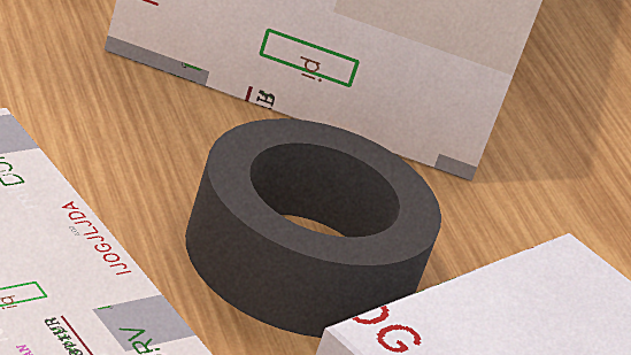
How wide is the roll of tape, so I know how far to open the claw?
0.05 meters

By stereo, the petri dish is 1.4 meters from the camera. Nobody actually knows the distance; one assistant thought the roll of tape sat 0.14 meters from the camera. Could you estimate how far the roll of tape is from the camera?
0.43 meters

